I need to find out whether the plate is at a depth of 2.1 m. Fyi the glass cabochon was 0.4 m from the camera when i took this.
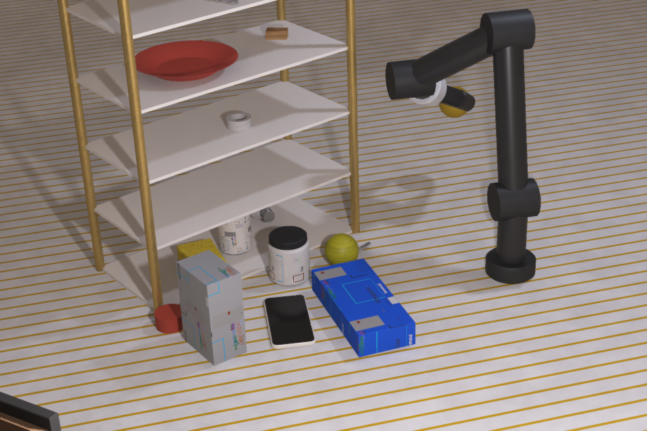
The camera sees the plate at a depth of 2.2 m.
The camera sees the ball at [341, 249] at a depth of 2.2 m.
